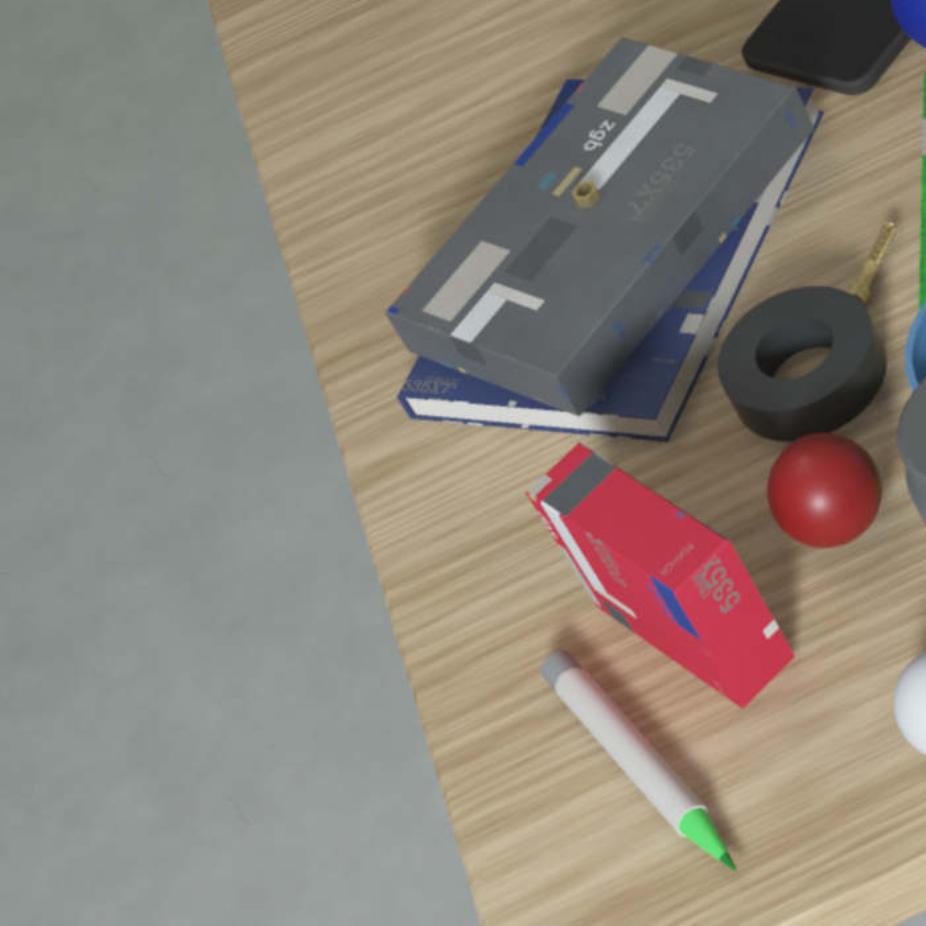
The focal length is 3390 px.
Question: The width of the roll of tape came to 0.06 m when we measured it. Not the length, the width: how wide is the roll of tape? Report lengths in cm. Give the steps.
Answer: True span = 6.0 cm (as stated)
So the width is 6.0 cm.
